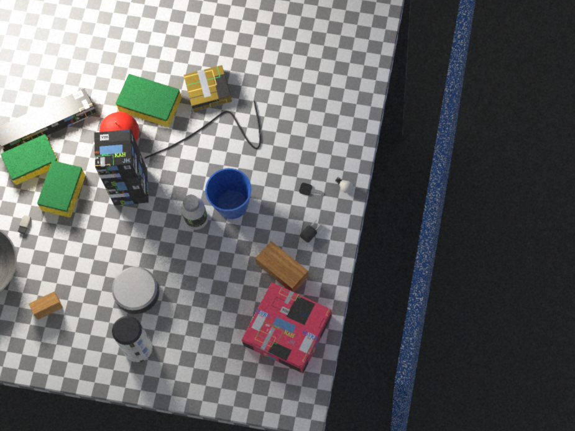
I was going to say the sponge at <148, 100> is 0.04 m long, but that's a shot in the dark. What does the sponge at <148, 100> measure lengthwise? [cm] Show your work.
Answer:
Depth ≈ 264.8 cm
Opposite edges: (120, 91), (176, 109)
Span in the image = √((176 − 120)² + (109 − 91)²) = 59 px
Focal length ≈ 1350 px
Real span = depth × span in the image / focal length = 264.8 × 59 / 1350 = 11.6 cm
